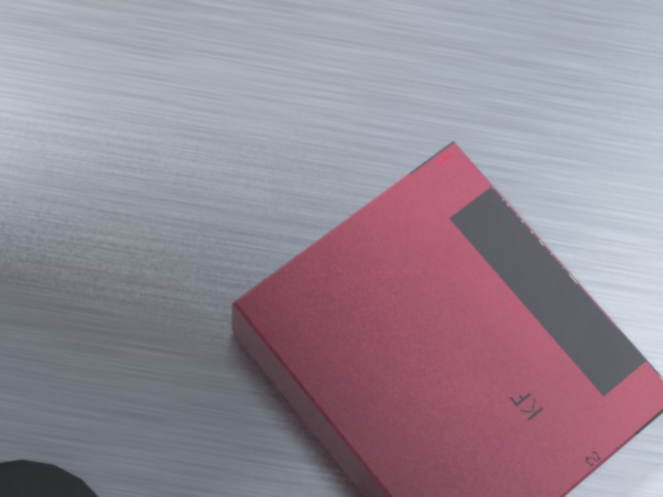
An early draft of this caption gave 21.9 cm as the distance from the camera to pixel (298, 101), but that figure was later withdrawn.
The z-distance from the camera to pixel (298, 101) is 37.5 cm.
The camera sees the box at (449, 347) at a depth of 32.6 cm.
